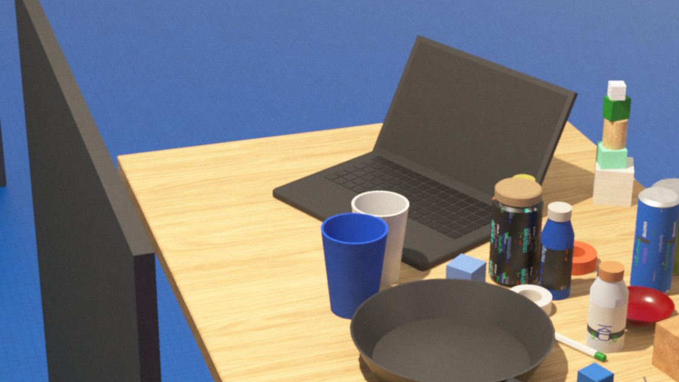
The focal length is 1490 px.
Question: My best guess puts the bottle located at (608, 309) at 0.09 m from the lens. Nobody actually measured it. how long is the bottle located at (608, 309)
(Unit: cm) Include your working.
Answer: Distance from the camera ≈ 177.4 cm
Edges: (603, 352), (612, 260)
Span in the image = √((612 − 603)² + (352 − 260)²) = 92 px
Physical span = distance from the camera × span in the image ÷ focal length = 177.4 × 92 ÷ 1490 = 11.0 cm
